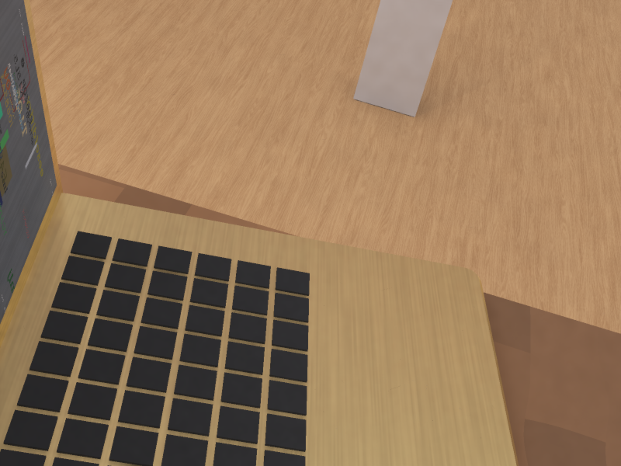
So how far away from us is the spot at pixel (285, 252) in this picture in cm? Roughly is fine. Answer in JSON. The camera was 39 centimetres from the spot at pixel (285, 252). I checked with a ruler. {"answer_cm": 39}
